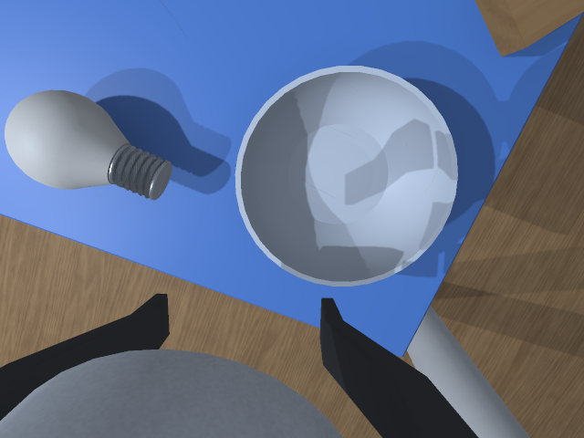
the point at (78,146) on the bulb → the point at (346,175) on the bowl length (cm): 15.4
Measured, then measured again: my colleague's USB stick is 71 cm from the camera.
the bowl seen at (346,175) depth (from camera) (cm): 22.7
